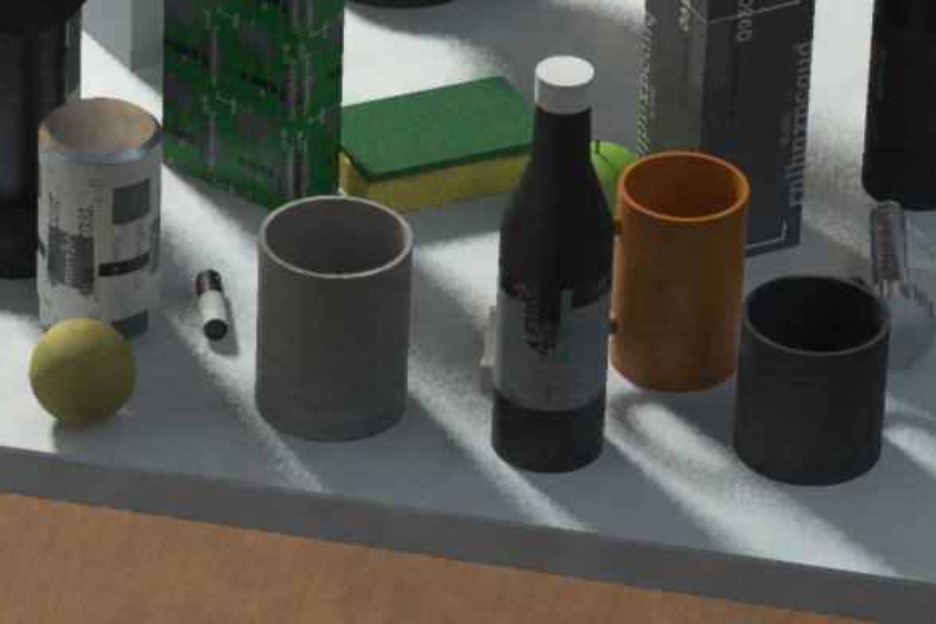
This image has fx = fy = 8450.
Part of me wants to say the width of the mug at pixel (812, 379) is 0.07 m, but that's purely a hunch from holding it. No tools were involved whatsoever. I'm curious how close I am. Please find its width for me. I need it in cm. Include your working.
Depth ~ 445.3 cm
Opposite edges: (737, 375), (886, 384)
Span in the image = sqrt((886 - 737)**2 + (384 - 375)**2) = 149 px
Physical span = depth * span in the image / focal length = 445.3 * 149 / 8450 = 7.9 cm
